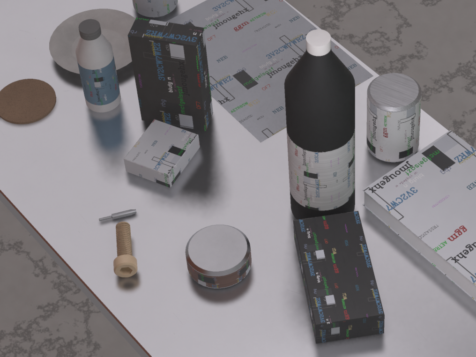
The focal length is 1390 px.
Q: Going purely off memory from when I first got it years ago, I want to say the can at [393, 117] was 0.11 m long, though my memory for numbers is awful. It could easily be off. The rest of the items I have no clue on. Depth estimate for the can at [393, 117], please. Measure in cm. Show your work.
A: Physical span ≈ 12.5 cm
Opposite edges: (393, 161), (394, 73)
Span in pixels = √((394 − 393)² + (161 − 73)²) = 88 px
Depth = focal length × physical span / span in pixels = 1390 × 12.5 / 88 = 197.4 cm
